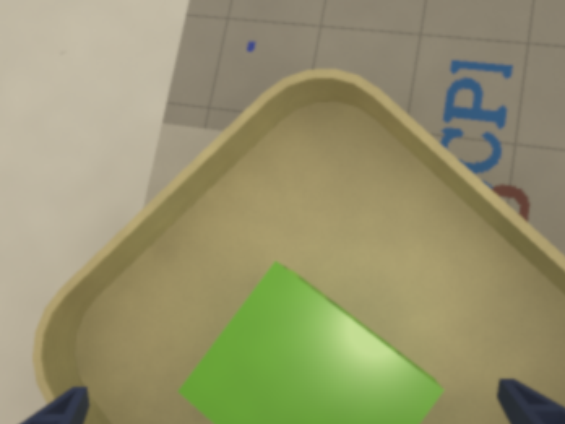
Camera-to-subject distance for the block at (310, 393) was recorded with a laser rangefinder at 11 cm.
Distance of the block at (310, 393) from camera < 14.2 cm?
Yes
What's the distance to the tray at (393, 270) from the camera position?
13.5 cm
